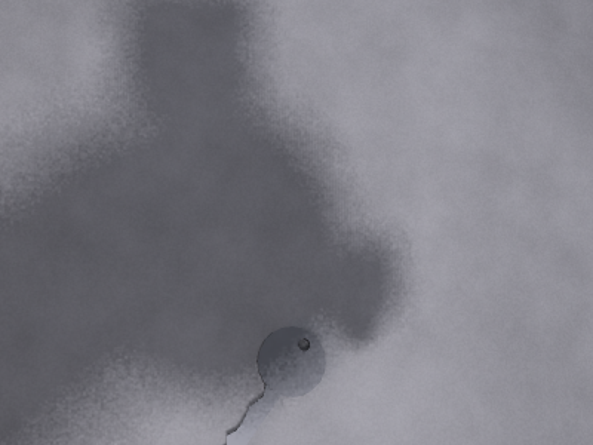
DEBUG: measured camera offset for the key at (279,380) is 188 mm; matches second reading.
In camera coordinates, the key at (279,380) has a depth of 188 mm.
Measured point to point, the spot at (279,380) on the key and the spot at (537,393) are 76 mm apart.
